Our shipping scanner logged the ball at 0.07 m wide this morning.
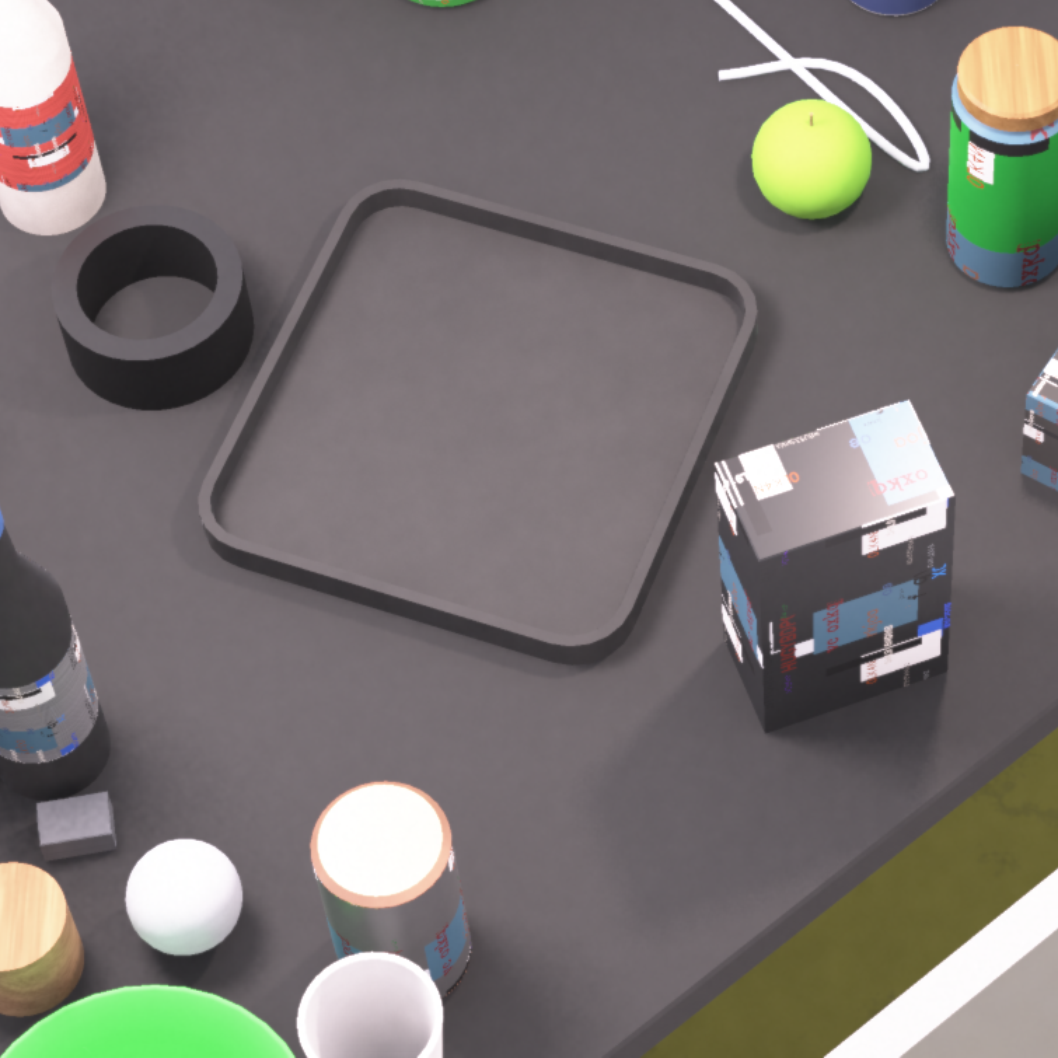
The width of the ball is 0.07 m.
